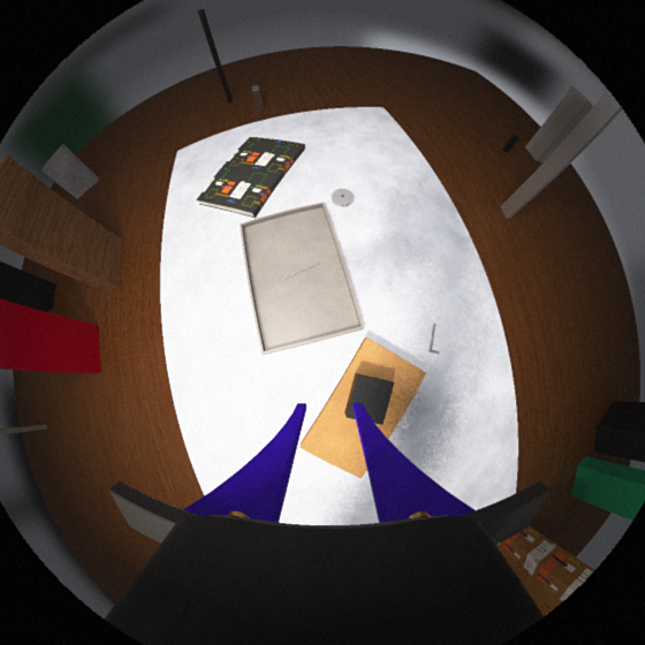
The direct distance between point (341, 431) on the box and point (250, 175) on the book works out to 51 centimetres.
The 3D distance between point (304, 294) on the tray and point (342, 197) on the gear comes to 21 centimetres.
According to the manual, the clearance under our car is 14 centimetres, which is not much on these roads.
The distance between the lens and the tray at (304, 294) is 37 centimetres.
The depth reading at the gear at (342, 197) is 39 centimetres.
